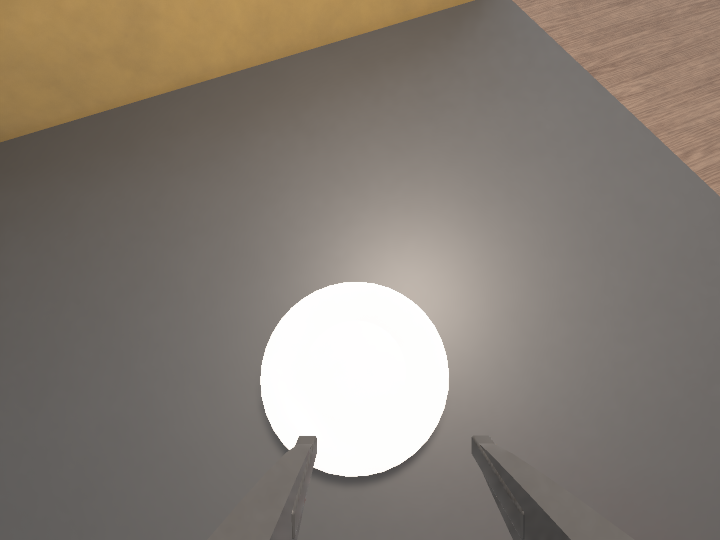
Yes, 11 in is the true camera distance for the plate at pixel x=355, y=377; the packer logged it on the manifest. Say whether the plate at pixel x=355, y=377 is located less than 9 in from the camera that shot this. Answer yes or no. no
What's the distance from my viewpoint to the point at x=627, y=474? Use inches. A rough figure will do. approx. 10 in
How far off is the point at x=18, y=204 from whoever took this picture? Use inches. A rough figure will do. approx. 15 in
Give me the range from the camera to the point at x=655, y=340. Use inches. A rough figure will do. approx. 11 in
